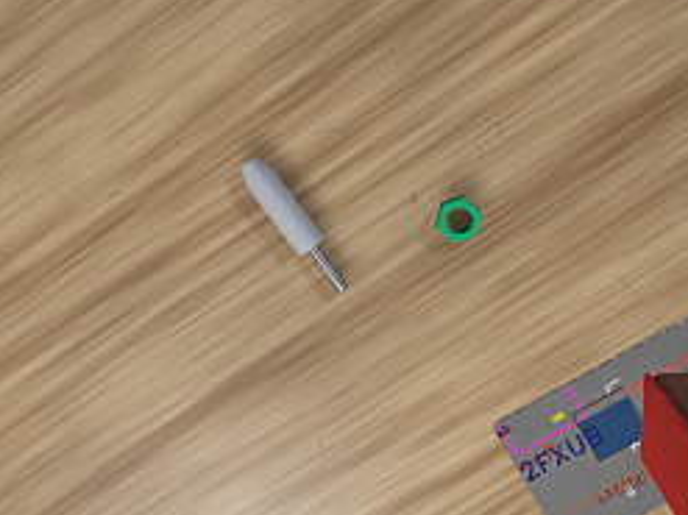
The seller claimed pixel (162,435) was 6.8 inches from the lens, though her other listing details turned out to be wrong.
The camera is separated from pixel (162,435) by 12.3 inches.
